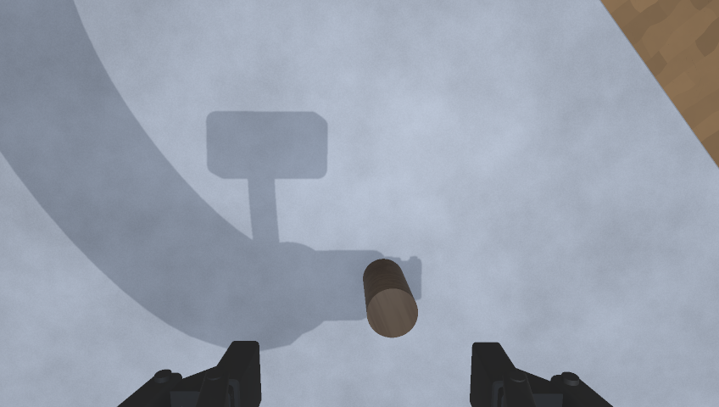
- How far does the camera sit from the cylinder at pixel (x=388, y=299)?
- Roughly 208 mm
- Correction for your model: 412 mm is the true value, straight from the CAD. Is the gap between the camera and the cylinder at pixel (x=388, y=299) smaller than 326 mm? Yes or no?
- No
